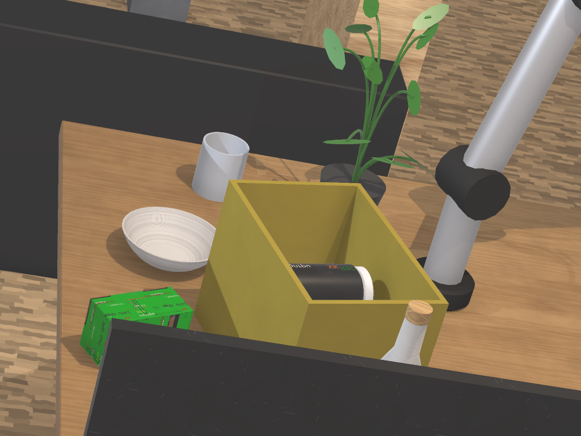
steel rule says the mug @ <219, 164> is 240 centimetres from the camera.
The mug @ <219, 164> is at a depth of 240 centimetres.
